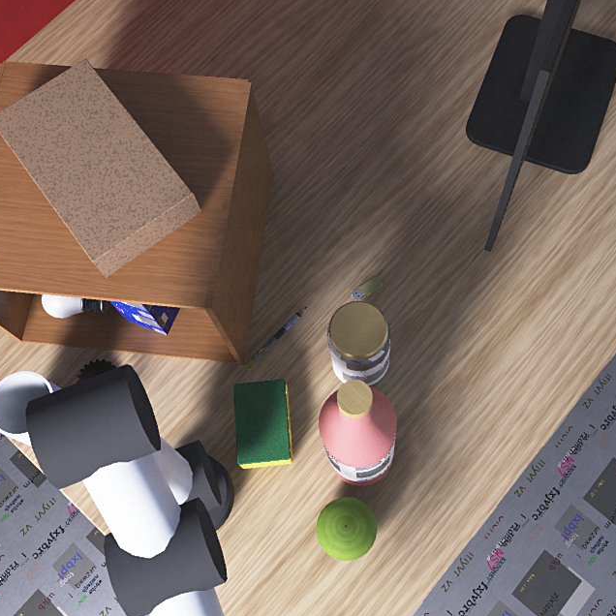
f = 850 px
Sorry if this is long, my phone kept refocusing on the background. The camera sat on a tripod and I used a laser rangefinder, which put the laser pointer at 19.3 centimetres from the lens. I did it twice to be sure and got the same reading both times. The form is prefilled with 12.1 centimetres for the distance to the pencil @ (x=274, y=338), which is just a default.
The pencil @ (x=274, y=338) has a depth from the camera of 104.7 centimetres.
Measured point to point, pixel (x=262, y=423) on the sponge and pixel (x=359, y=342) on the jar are 16.5 centimetres apart.
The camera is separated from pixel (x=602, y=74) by 112.6 centimetres.
